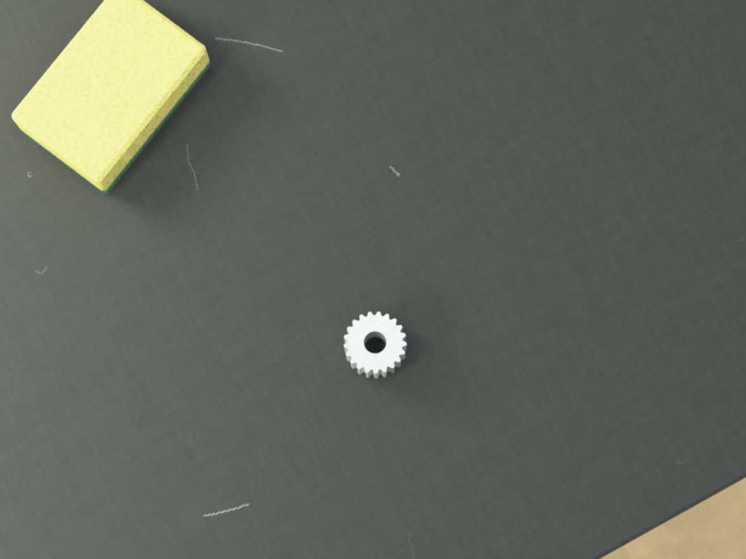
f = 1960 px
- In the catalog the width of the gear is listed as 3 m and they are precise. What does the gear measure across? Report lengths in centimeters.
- That 3 m doesn't fit this picture. I'd estimate 3 cm.
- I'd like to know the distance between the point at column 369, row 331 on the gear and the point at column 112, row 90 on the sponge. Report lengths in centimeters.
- 17.7 cm
